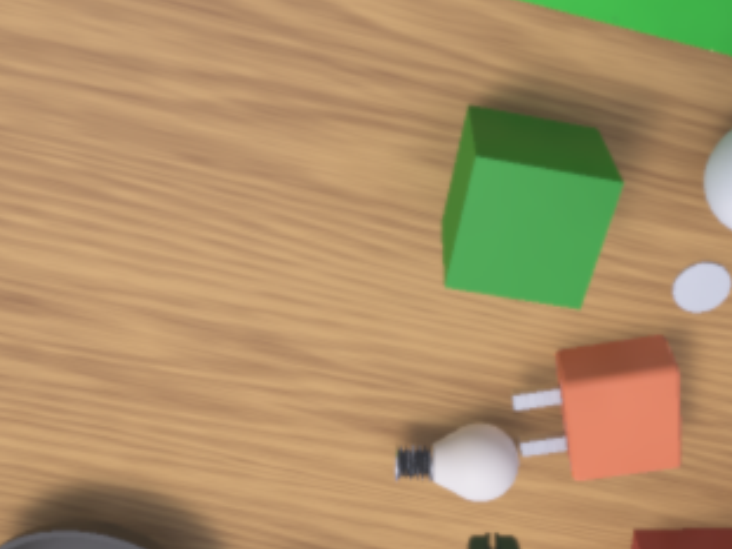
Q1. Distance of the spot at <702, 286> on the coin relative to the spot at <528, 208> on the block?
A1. About 0.09 metres, straight-line.

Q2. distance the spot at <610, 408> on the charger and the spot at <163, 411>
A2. 0.163 metres

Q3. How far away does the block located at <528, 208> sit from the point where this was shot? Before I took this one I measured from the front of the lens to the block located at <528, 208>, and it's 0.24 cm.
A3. It looks closer to 0.24 metres, so I'd double-check that 0.24 cm.

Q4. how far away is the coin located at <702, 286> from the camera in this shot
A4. The depth is 0.293 metres.

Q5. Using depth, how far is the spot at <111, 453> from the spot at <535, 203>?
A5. Close to 0.199 metres.

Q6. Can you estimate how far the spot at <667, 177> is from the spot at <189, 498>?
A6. About 0.219 metres apart.

